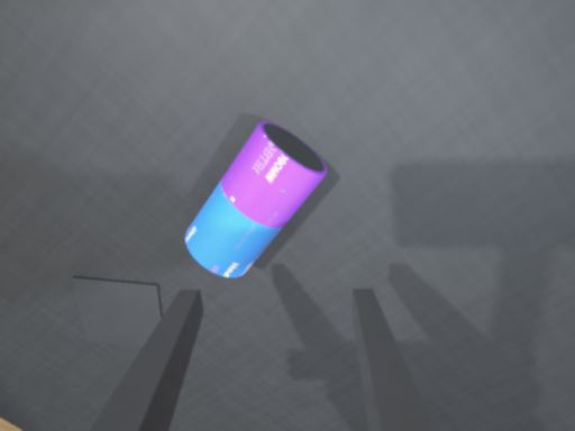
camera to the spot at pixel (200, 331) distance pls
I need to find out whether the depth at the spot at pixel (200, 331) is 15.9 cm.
Its depth is about 22.2 cm.

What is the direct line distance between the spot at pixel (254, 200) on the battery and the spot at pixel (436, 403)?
It comes to 18.6 cm.

